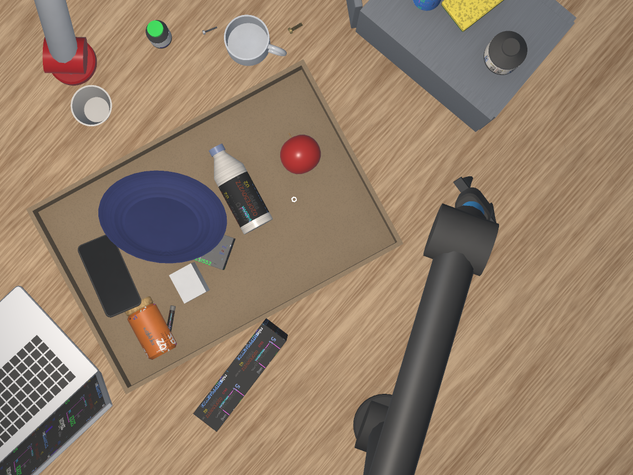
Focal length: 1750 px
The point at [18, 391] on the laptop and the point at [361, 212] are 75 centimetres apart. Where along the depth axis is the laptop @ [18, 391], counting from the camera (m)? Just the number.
3.39
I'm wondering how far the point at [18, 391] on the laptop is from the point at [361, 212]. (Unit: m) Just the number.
0.75
